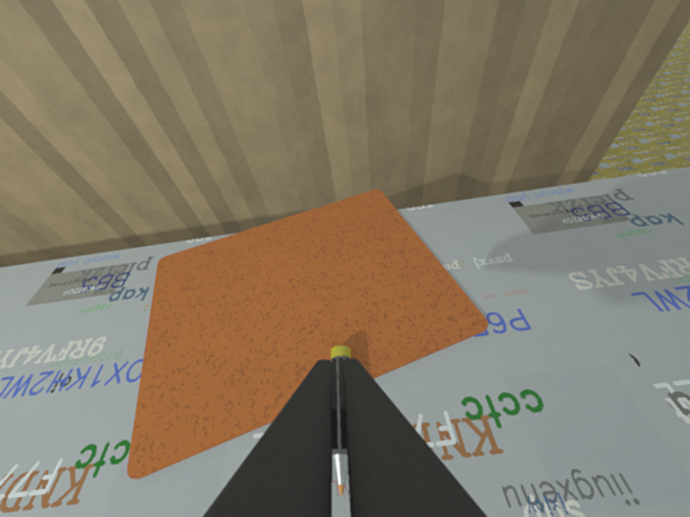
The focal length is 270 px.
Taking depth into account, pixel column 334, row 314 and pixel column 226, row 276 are 12.7 cm apart.
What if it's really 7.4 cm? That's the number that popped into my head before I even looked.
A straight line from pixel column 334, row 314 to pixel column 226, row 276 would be 12.7 cm long.
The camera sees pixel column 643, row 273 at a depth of 23.7 cm.
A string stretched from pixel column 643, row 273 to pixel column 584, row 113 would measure 51.2 cm.
